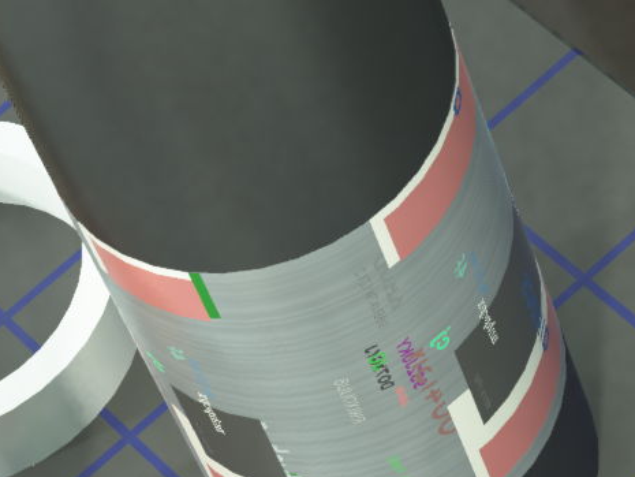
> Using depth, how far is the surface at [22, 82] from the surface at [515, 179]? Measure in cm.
My estimate is 24.6 centimetres.
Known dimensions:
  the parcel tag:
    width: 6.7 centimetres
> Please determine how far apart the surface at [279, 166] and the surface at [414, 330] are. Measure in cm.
roughly 7.2 centimetres
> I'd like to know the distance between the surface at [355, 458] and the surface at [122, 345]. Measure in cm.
I'd say 13.5 centimetres.
